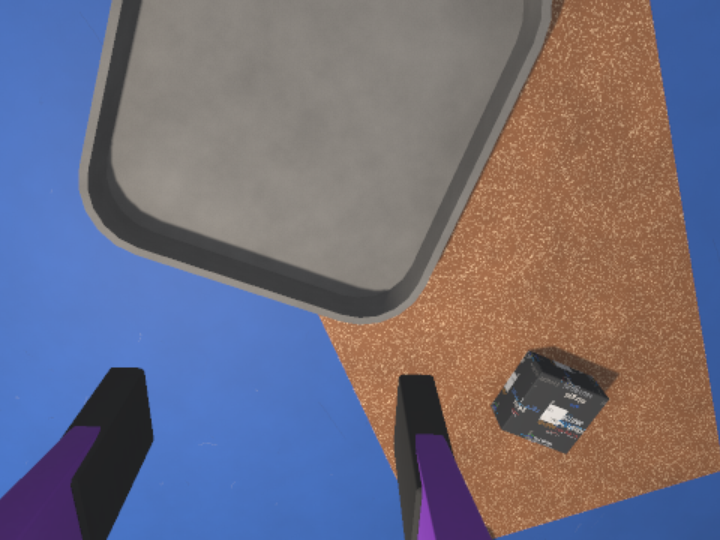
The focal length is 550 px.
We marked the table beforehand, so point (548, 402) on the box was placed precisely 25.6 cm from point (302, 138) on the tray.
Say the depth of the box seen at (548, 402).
40.4 cm.
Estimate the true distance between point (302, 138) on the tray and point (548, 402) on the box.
25.6 cm.
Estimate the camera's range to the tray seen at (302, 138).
34.6 cm.
